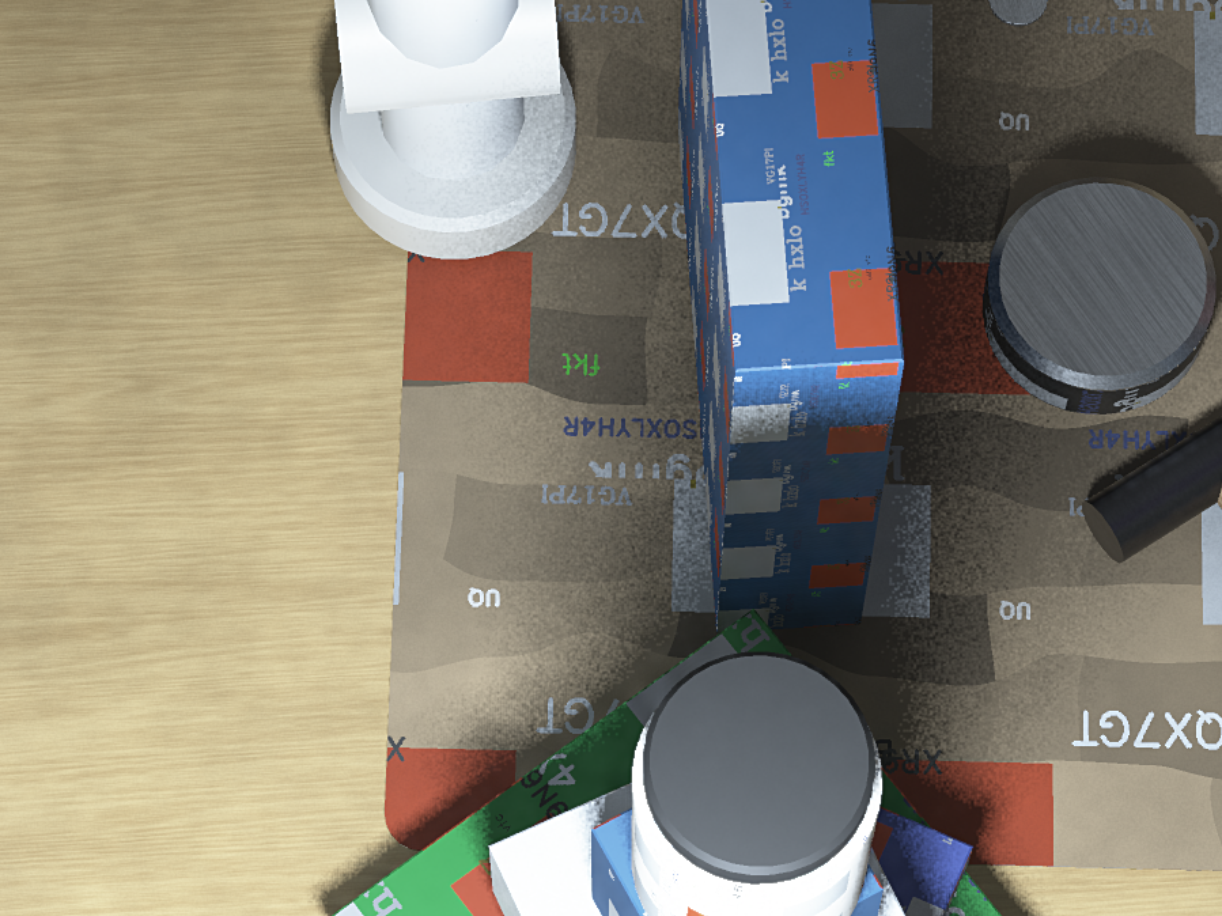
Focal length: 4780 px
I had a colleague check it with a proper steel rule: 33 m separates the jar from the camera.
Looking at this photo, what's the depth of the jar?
About 1.4 m, going by the photo. Is 33 m a typo?
